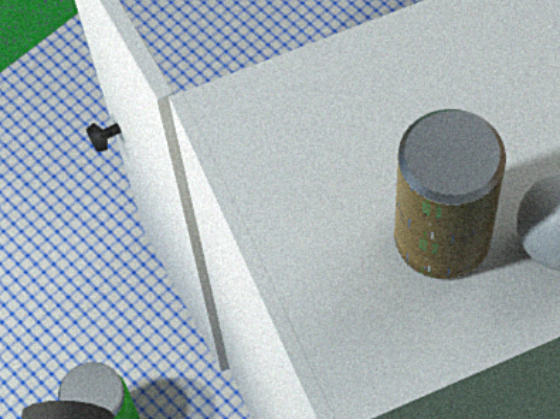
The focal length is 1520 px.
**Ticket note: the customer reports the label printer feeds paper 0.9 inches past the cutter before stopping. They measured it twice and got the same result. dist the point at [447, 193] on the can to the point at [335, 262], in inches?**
5.5 inches

